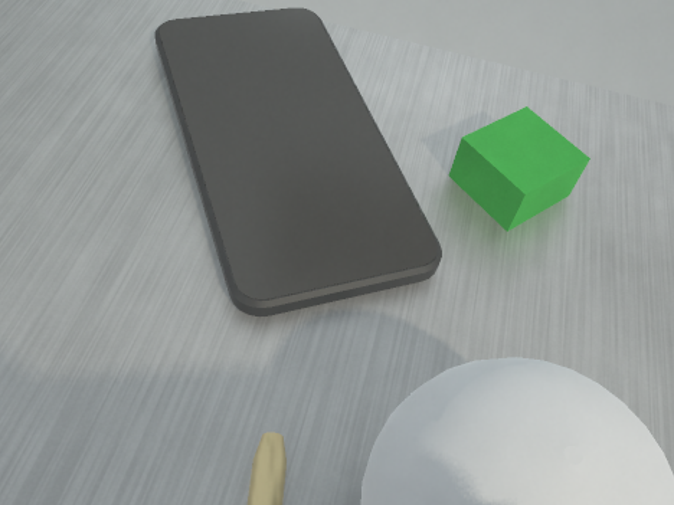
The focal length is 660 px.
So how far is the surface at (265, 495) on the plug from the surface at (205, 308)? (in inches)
2.5 inches.
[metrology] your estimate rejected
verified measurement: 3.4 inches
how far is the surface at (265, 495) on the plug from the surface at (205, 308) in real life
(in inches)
3.4 inches.
